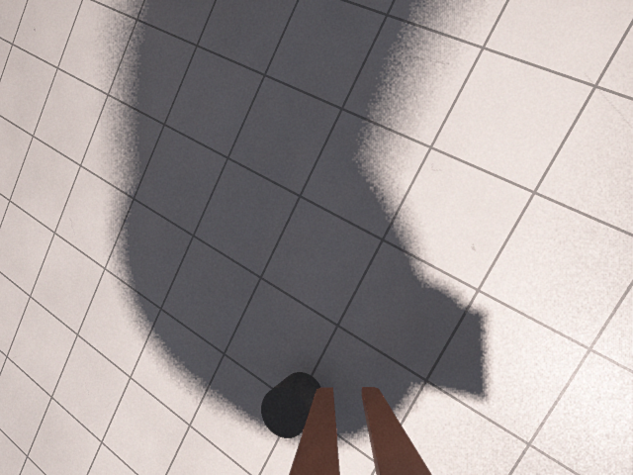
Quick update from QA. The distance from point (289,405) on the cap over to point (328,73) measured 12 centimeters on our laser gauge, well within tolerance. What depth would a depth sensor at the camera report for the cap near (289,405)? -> Around 13.9 centimeters
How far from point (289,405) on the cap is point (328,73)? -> 12 centimeters
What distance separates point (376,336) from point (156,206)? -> Around 10.9 centimeters
